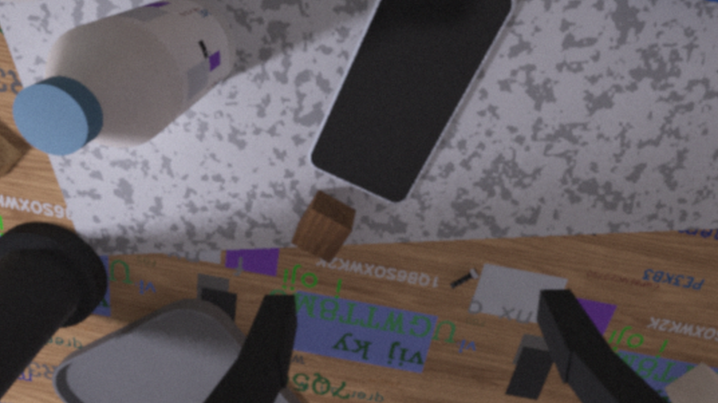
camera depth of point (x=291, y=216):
42.6 centimeters
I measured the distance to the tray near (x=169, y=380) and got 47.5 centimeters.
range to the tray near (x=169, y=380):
47.5 centimeters
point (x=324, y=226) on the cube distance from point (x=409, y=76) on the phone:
10.8 centimeters
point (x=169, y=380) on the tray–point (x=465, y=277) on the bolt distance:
26.2 centimeters
